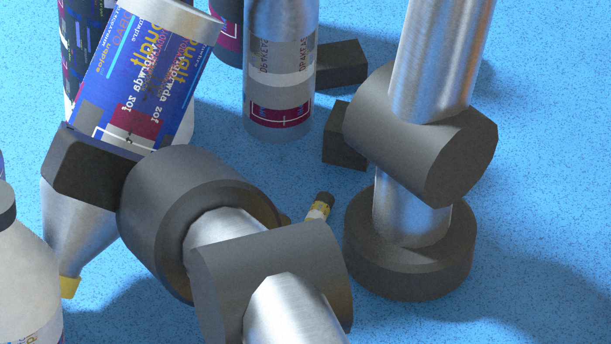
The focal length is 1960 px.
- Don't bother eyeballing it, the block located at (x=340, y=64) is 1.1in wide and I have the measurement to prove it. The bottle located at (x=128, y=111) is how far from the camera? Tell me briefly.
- The bottle located at (x=128, y=111) is at a depth of 34.7in.
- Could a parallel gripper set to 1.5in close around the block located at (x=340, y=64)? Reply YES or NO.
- YES
